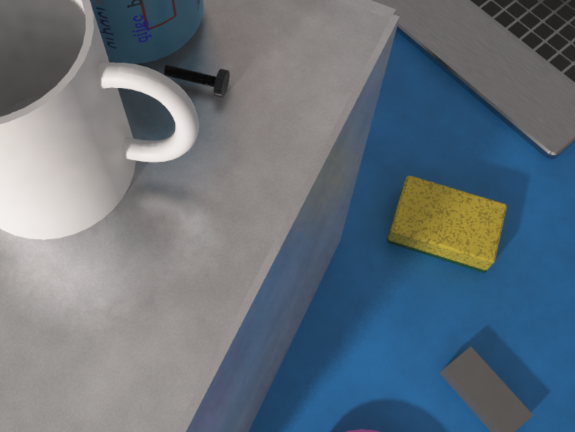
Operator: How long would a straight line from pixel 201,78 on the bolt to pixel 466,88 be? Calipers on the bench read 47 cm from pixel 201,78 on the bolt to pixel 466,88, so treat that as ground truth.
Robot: 47 cm
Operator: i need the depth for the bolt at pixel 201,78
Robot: 36.6 cm
